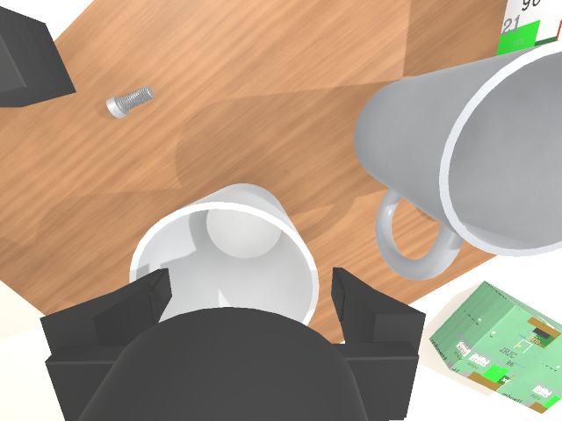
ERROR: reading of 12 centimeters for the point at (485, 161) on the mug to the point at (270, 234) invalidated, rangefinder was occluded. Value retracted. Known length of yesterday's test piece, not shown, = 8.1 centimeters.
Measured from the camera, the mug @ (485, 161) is 15.8 centimeters away.
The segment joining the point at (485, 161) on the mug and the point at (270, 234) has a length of 14.2 centimeters.
